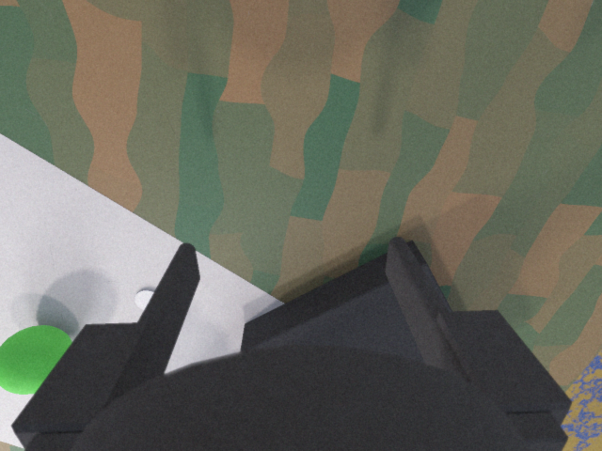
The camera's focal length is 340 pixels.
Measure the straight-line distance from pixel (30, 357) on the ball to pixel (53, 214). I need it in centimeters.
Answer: around 9 cm
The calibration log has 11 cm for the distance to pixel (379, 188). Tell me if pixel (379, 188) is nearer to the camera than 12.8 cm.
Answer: yep
